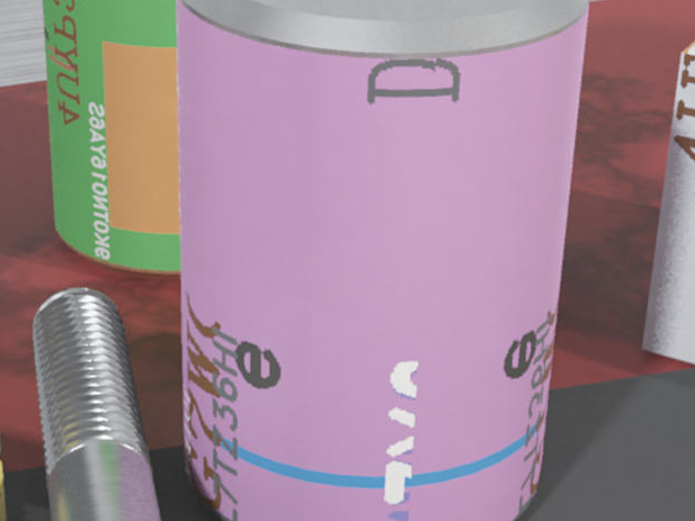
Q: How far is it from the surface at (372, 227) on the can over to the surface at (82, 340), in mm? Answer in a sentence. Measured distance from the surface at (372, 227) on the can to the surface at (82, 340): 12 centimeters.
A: The direct distance between the surface at (372, 227) on the can and the surface at (82, 340) works out to 120 millimetres.
